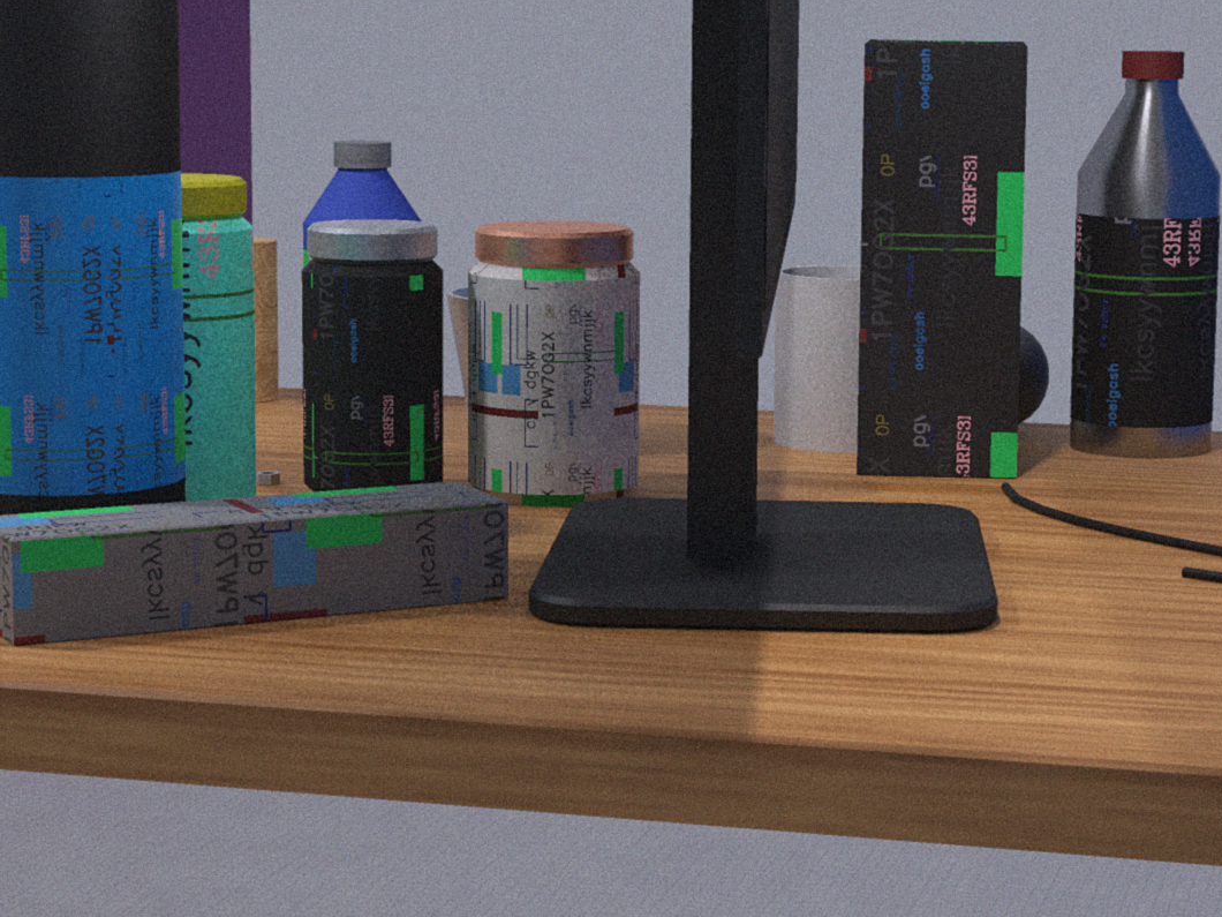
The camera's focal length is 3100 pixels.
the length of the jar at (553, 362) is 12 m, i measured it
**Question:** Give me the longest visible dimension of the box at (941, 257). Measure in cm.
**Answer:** 20 centimetres.

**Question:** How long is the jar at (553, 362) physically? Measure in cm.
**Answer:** I think there's been a mix-up: it looks like 12 centimetres, not 12 m.

